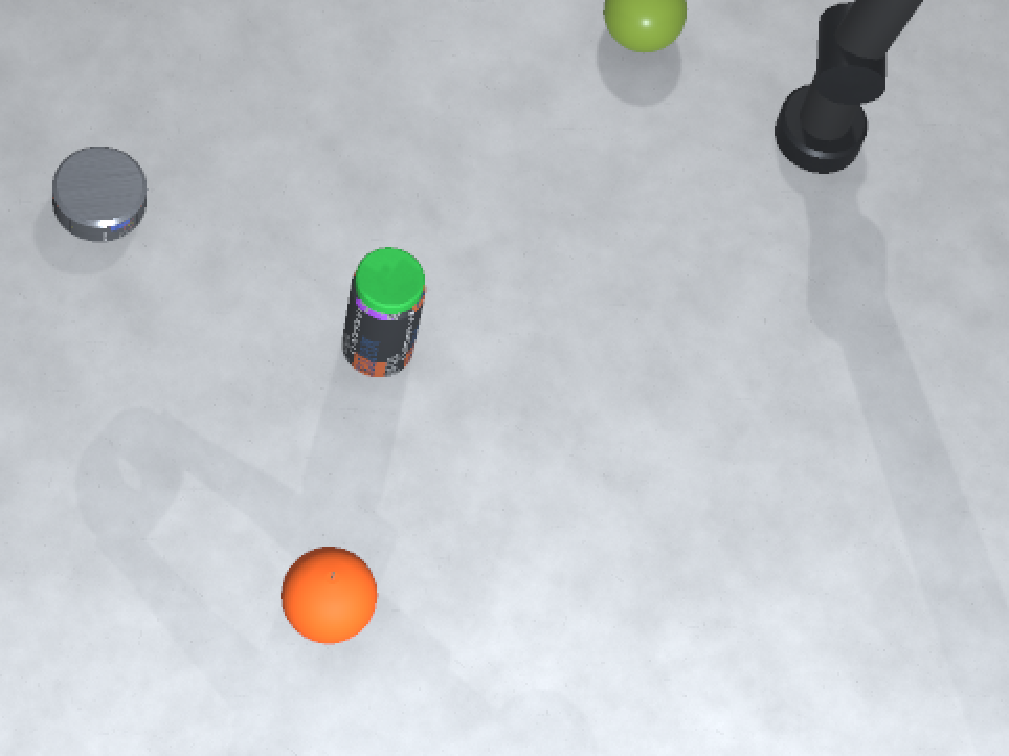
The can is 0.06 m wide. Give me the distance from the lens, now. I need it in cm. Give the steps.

Real span ≈ 6.0 cm (given)
Opposite edges: (53, 194), (145, 194)
Span in the image = 145 − 53 = 92 px
Focal length ≈ 2830 px
Depth = focal length × real span ÷ span in the image = 2830 × 6.0 ÷ 92 = 184.6 cm
